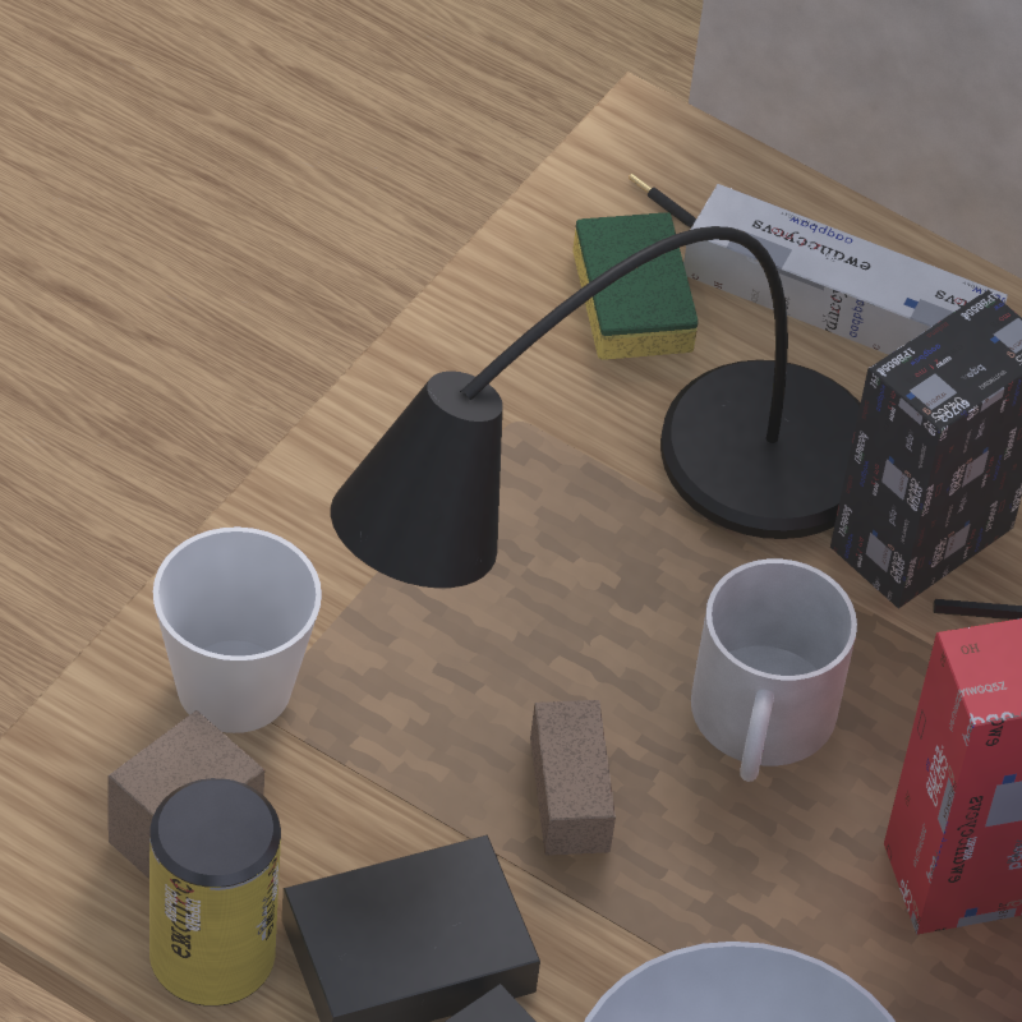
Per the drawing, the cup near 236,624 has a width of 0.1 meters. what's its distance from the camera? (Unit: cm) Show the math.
Physical size = 10.0 cm (as stated)
Opposite edges: (154, 602), (304, 651)
Size in the image = sqrt((304 - 154)^2 + (651 - 602)^2) = 158 px
Focal length: about 4170 px
Depth = focal length * physical size / size in the image = 4170 * 10.0 / 158 = 263.9 cm
